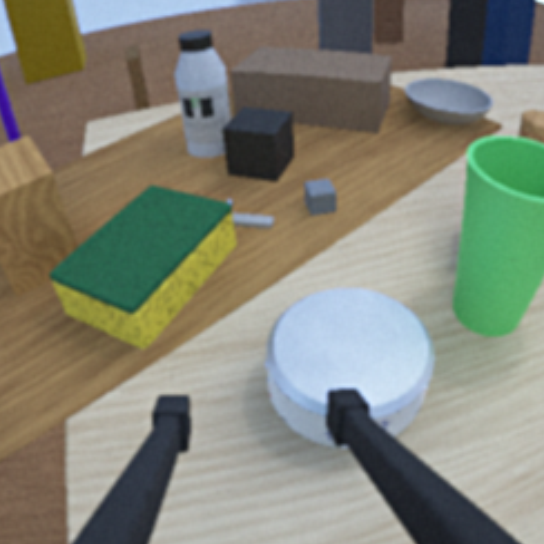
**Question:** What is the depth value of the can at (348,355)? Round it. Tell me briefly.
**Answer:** Estimated at 24 centimeters.

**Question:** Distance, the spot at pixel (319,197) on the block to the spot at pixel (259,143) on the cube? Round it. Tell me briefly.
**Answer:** Roughly 7 centimeters in a straight line.

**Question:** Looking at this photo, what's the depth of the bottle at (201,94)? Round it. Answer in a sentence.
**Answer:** That's 42 centimeters.

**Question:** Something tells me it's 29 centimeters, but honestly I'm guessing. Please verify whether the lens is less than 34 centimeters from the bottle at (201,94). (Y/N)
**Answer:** N.

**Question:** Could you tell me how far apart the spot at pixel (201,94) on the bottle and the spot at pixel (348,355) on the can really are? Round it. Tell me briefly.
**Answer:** Just about 29 centimeters.

